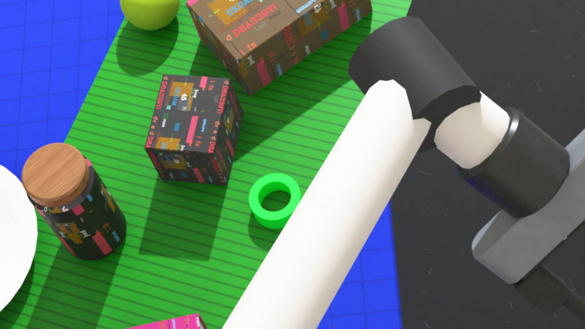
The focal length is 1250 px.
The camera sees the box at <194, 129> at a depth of 116.2 cm.
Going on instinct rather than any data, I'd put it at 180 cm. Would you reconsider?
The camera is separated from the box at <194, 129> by 116.2 cm.
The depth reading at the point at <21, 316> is 117.4 cm.
